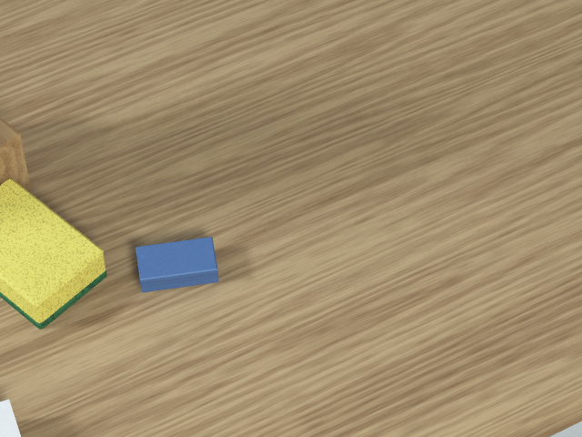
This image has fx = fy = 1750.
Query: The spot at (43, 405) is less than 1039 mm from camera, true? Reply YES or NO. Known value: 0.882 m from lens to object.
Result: YES.
